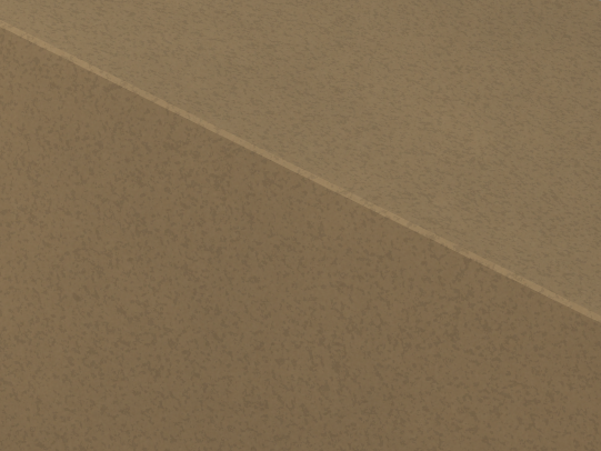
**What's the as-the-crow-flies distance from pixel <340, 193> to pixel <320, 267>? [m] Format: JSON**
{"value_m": 0.014}

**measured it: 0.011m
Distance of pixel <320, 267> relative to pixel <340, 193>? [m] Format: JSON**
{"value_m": 0.011}

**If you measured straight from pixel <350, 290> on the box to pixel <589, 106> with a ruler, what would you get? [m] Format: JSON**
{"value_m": 0.06}

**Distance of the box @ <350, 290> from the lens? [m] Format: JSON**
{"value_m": 0.522}

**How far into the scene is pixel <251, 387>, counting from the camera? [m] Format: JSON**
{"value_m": 0.534}

